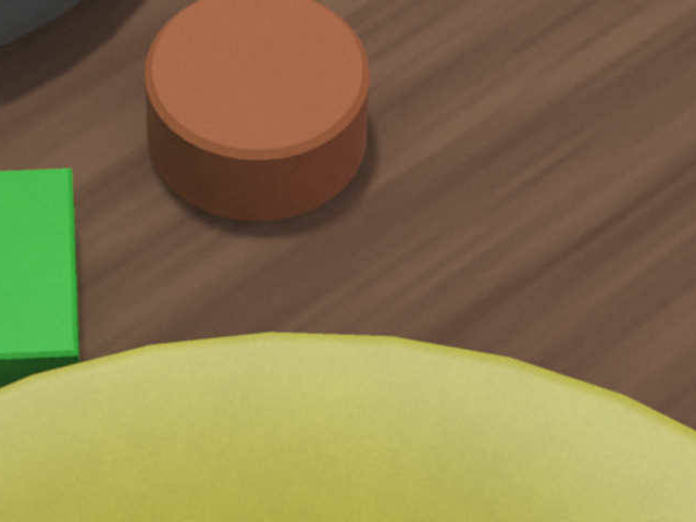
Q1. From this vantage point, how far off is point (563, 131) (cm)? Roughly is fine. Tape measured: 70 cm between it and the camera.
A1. 70 cm.

